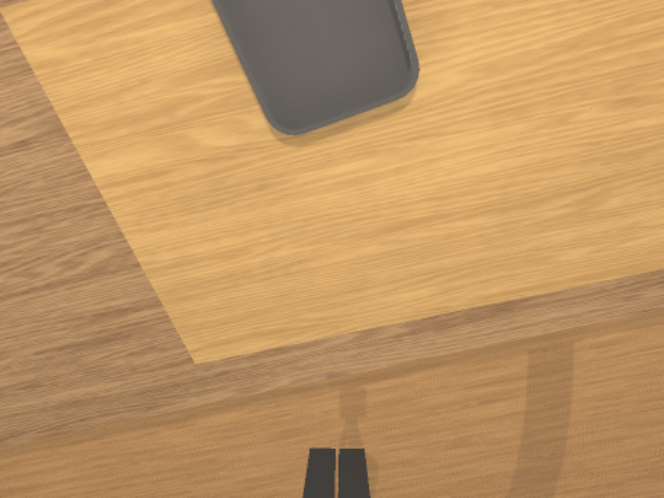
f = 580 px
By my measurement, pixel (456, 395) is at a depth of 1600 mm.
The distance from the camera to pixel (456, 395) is 1600 mm.
